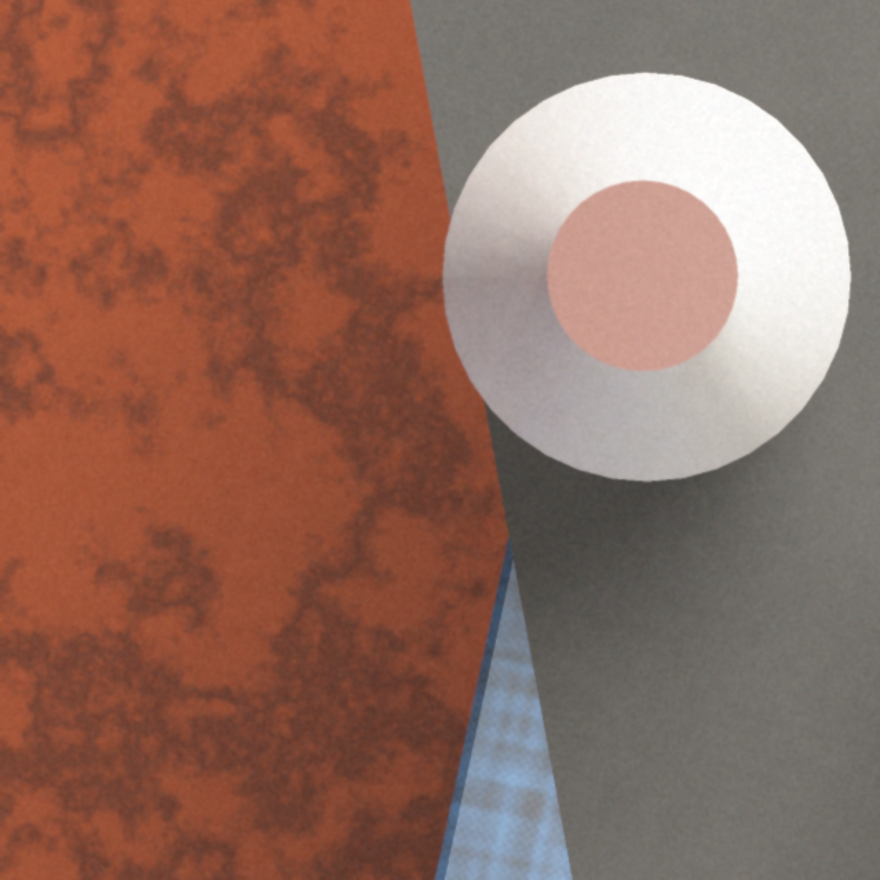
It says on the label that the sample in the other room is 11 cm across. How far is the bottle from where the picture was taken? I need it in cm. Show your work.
Real size ≈ 6.9 cm
Opposite edges: (502, 133), (789, 420)
Size in the image = √((789 − 502)² + (420 − 133)²) = 406 px
Focal length ≈ 3950 px
Depth = focal length × real size / size in the image = 3950 × 6.9 / 406 = 67.1 cm
